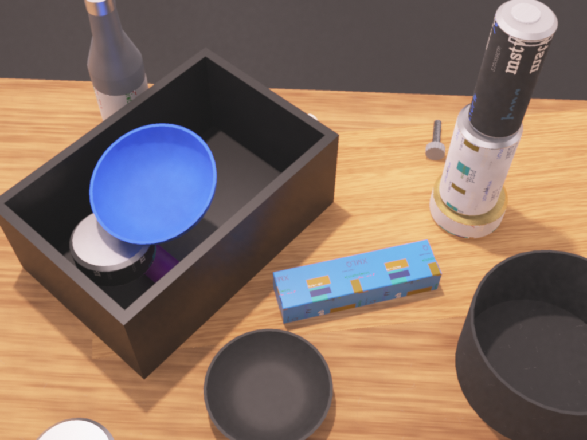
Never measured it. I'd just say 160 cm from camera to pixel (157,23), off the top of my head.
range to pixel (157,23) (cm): 212.7
